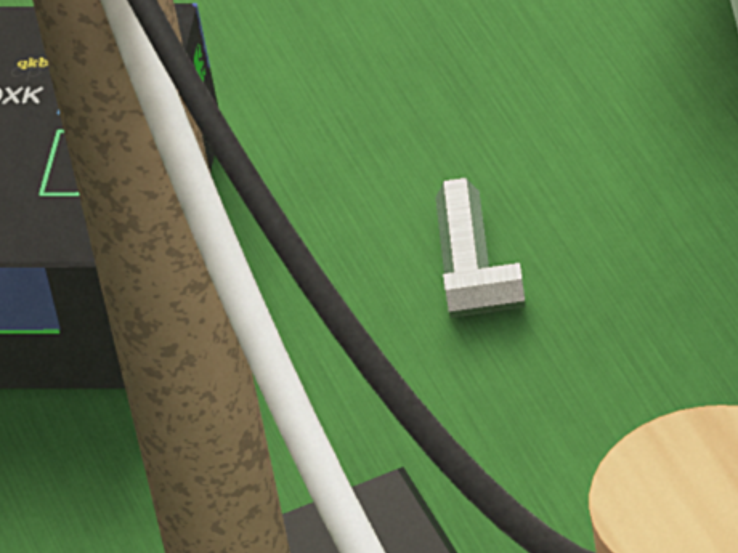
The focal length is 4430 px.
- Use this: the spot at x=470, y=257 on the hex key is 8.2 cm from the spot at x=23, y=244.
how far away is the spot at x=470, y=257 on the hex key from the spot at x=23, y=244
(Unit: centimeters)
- 8.2 cm
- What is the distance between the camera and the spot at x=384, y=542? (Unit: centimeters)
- about 74.8 cm
